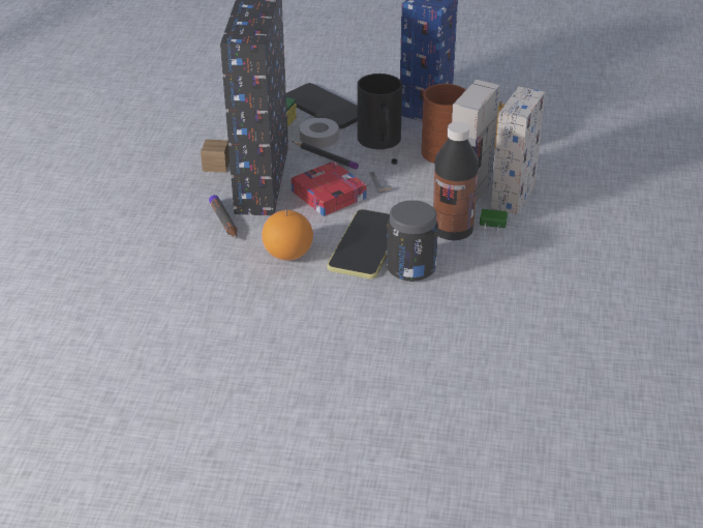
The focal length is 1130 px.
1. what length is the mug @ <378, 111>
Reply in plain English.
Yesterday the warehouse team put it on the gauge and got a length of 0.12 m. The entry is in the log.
It's 0.12 m long.
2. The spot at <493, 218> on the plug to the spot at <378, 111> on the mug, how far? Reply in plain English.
Straight line: 0.27 m.
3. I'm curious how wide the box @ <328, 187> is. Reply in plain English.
0.09 m
